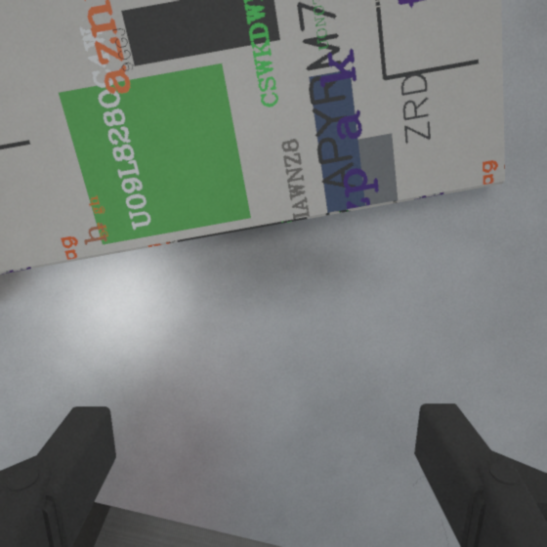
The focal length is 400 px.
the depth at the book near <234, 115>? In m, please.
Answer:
0.133 m
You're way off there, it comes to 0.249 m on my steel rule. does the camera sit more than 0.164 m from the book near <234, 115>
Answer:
yes
